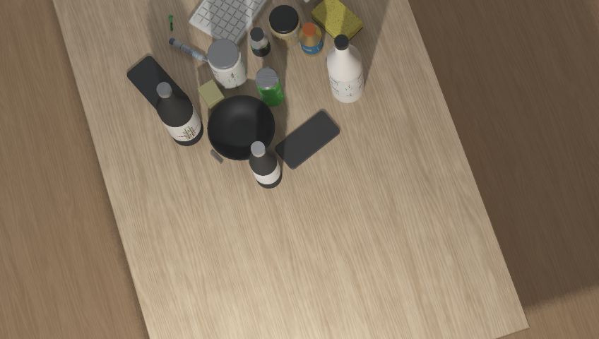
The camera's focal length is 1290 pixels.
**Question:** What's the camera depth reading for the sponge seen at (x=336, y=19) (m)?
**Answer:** about 2.99 meters

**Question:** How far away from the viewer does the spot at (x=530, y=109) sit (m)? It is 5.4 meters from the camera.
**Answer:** 5.4 meters

